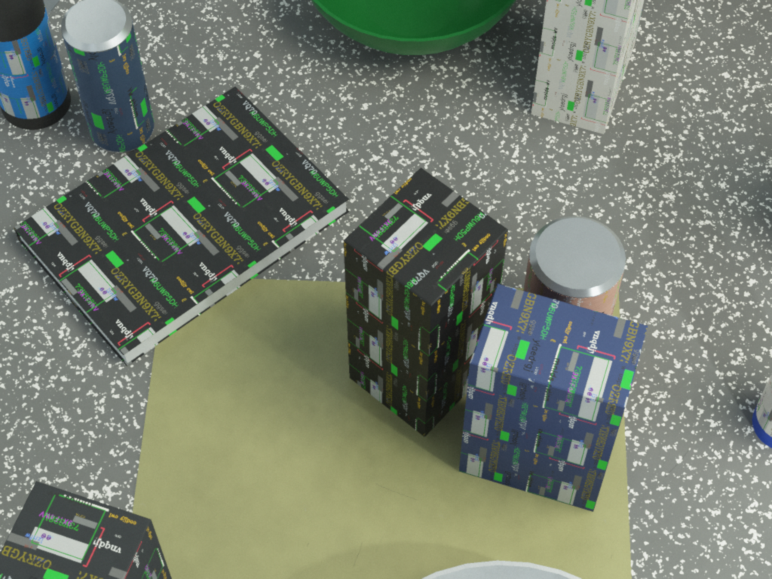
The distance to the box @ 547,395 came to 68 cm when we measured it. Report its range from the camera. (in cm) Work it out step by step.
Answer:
Distance from the camera ≈ 68.0 cm (given)
No estimate is needed, so the answer is 68.0 cm.
